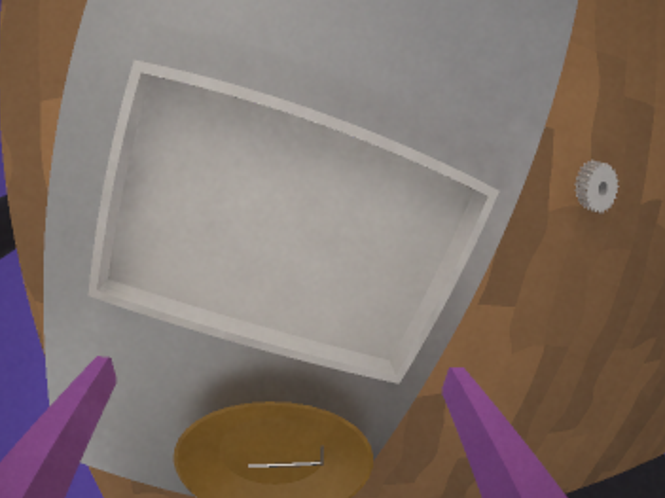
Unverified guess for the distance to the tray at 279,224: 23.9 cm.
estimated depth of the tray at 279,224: 20.2 cm.
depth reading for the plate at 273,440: 25.5 cm.
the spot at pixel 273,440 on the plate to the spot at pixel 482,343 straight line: 16.5 cm.
